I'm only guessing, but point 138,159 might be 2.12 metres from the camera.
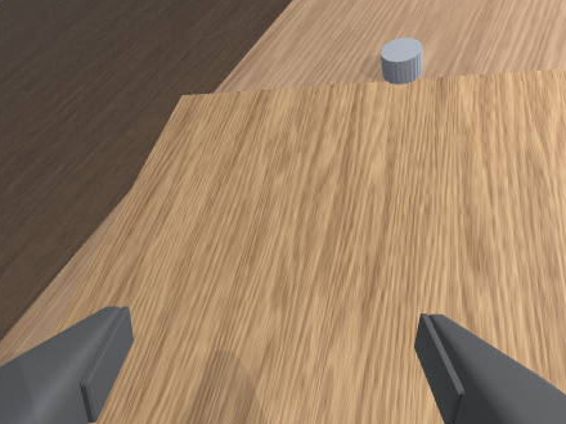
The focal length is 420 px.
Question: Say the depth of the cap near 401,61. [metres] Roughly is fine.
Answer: The camera is 0.31 metres from the cap near 401,61.

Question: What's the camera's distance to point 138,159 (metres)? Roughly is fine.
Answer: Somewhere near 1.87 metres.

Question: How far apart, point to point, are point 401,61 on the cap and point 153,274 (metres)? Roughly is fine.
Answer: I'd say 0.23 metres.

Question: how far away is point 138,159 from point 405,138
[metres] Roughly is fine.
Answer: My estimate is 1.75 metres.

